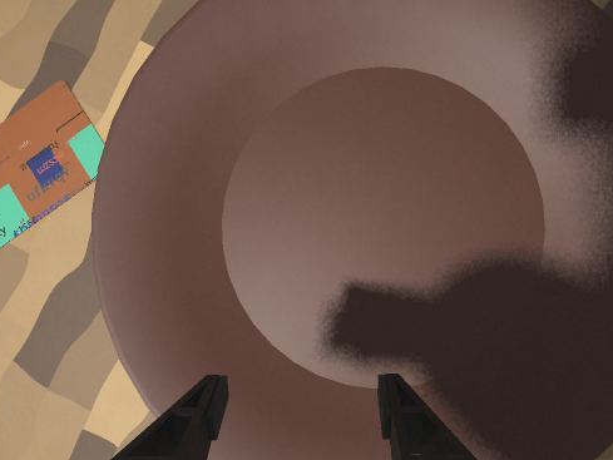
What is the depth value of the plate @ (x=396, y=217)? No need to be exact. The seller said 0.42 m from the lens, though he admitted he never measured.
0.26 m
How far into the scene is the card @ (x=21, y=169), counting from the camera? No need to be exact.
0.3 m
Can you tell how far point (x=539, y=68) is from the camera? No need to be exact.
0.24 m
